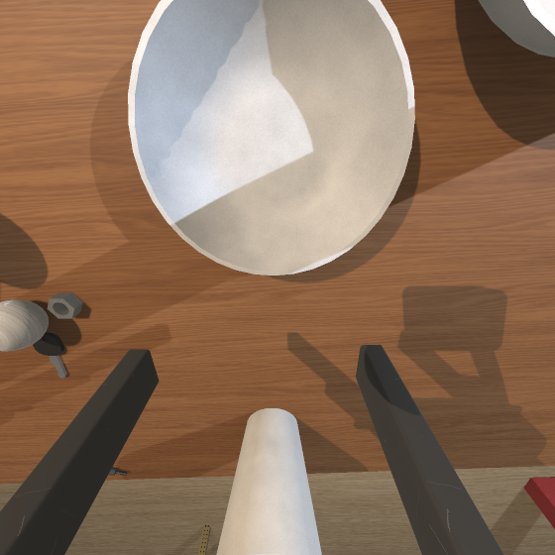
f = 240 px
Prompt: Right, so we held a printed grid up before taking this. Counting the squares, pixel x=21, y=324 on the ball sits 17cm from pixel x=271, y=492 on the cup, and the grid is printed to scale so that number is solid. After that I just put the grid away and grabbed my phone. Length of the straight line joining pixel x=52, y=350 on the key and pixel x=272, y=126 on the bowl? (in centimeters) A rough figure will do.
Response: 20

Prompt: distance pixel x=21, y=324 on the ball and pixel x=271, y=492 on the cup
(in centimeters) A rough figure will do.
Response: 17

